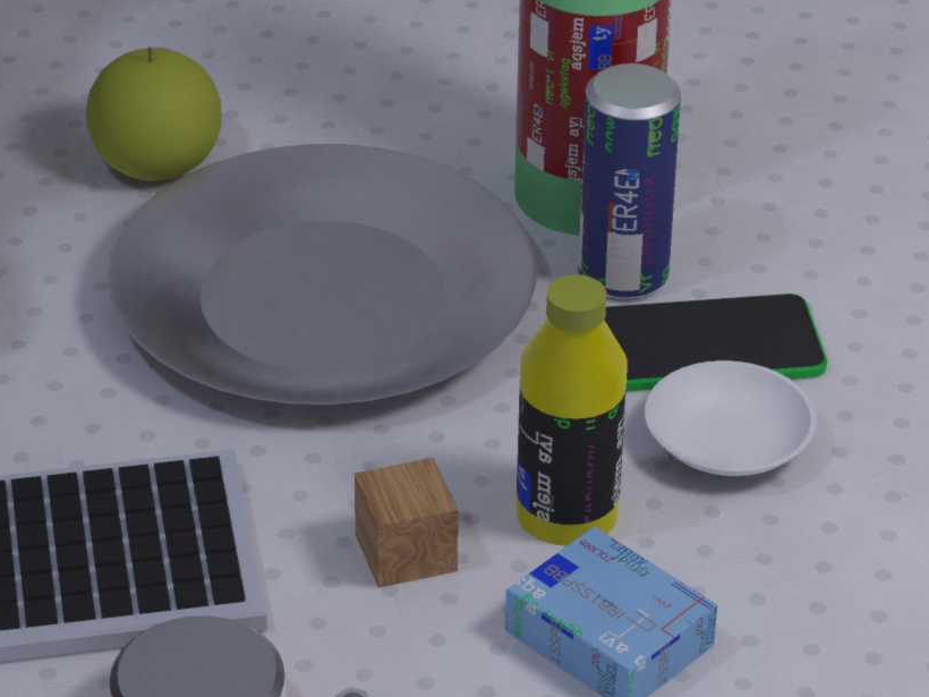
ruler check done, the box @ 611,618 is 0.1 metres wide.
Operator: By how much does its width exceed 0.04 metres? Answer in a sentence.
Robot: Going by the figure you gave, it's 0.06 metres.
